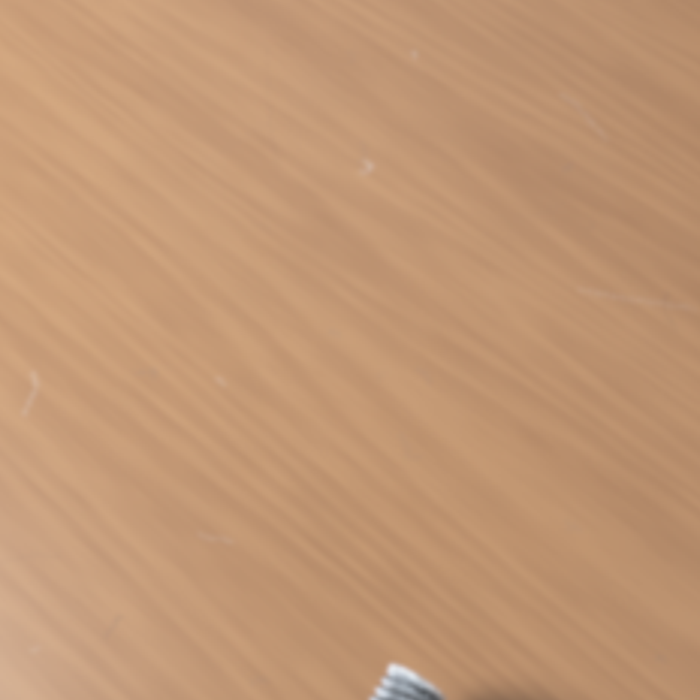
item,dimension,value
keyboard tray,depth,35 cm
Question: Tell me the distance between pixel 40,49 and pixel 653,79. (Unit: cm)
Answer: 14.9 cm

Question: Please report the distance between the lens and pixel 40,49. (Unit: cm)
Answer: 28.3 cm

